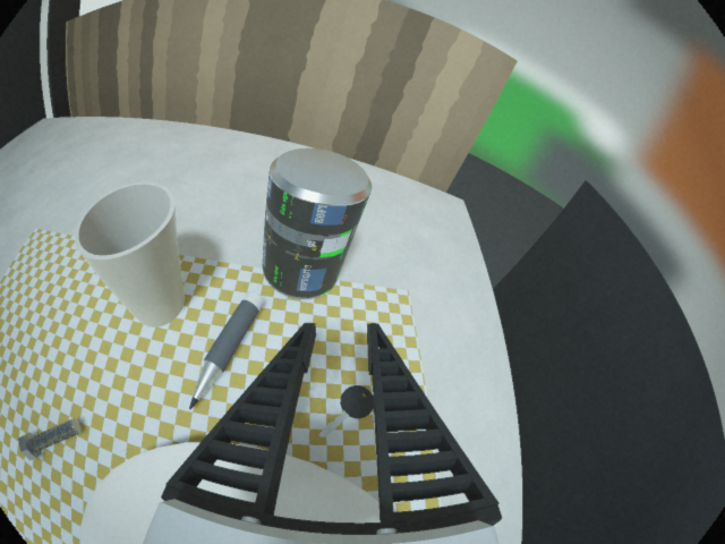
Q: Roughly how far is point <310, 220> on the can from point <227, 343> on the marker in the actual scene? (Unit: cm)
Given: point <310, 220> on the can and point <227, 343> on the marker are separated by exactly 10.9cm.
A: 10.9
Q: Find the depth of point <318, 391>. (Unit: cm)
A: 19.2
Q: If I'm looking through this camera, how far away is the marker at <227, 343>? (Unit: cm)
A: 17.6
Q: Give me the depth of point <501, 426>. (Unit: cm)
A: 21.1
